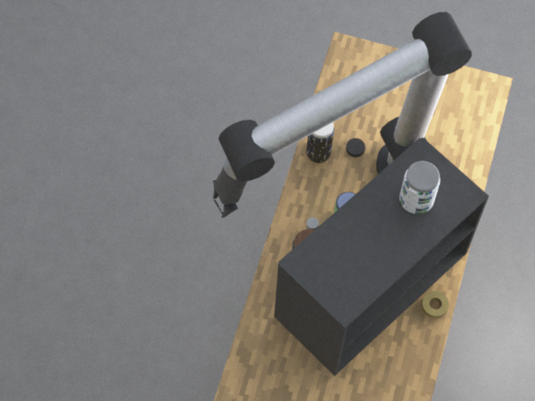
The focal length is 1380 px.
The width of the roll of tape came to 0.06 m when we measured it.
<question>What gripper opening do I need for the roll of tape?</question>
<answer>0.06 m</answer>
